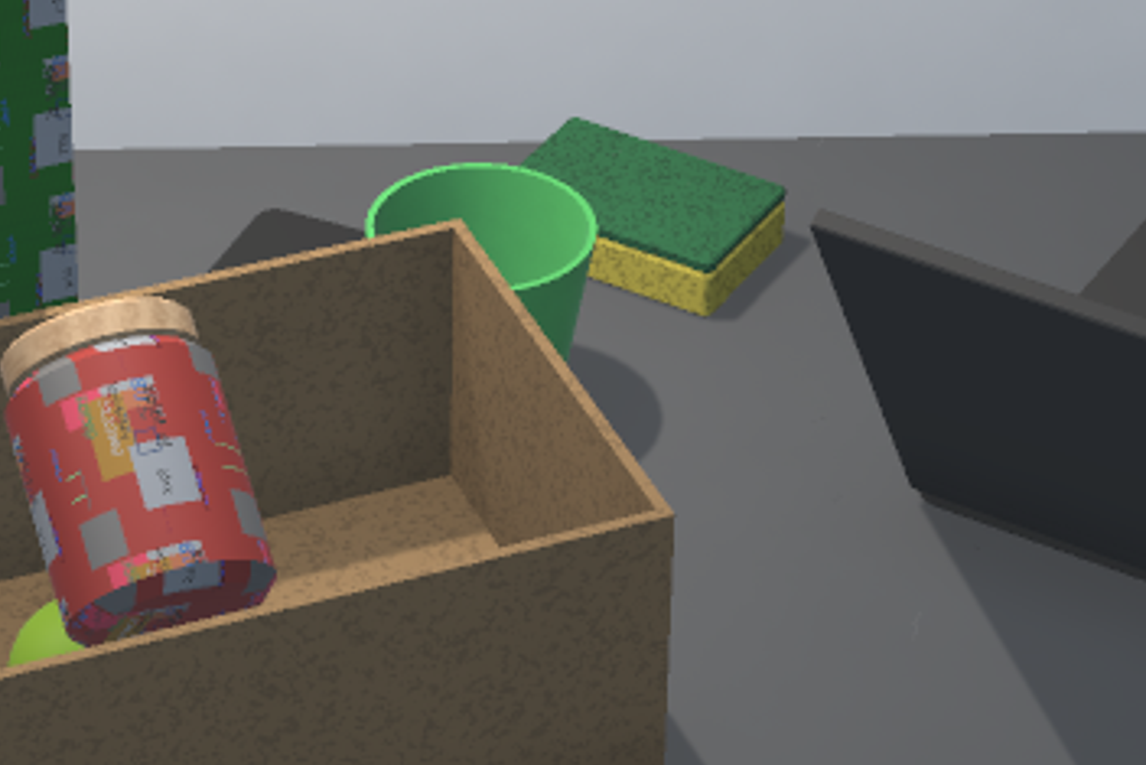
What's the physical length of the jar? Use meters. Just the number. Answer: 0.12
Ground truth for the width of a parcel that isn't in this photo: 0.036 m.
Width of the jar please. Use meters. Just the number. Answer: 0.08
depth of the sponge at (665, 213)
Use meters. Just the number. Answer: 2.18
